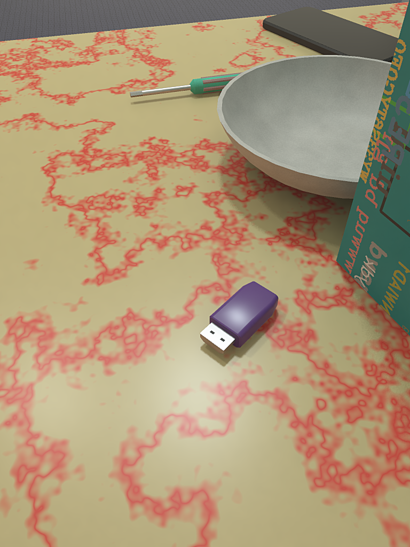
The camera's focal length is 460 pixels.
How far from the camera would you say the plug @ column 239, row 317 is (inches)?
8.3
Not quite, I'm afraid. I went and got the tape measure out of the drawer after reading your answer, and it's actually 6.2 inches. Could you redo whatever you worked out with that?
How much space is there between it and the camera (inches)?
6.2
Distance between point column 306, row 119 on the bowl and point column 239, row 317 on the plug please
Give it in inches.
5.9
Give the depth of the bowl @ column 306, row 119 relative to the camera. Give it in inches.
10.1
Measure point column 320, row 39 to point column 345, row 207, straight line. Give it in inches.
7.3
